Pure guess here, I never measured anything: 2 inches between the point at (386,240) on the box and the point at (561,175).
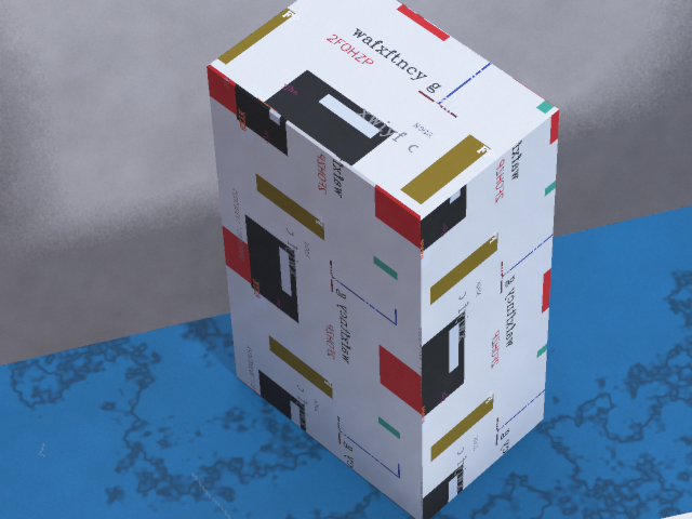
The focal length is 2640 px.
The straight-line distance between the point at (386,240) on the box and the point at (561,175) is 23.2 inches.
